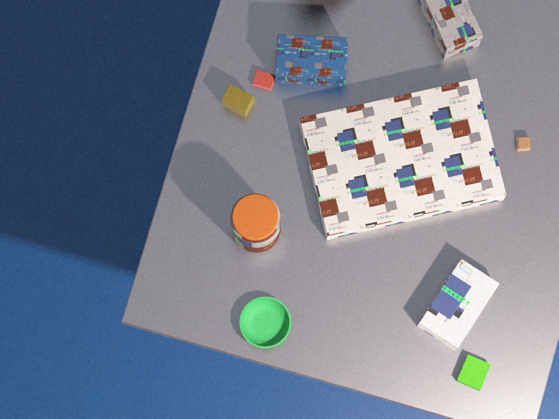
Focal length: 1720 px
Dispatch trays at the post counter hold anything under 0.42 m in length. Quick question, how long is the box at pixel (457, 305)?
~0.14 m
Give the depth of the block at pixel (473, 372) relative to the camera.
~2.91 m
